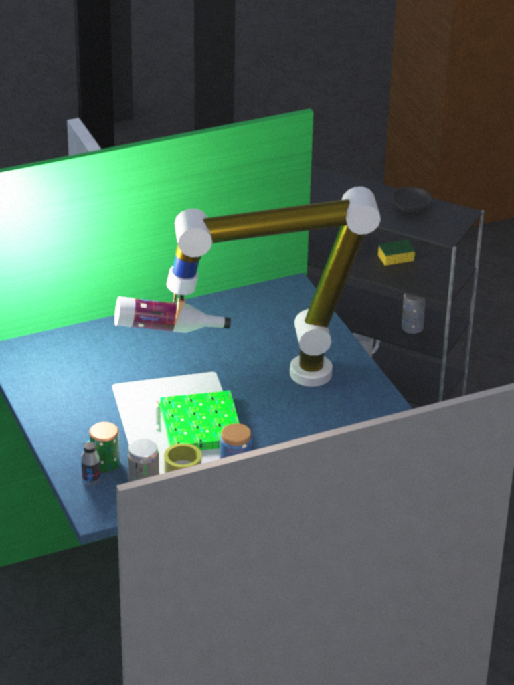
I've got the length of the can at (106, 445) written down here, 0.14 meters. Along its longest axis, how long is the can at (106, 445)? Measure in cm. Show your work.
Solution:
Real size ≈ 14.0 cm (from the question)
So the length is 14.0 cm.
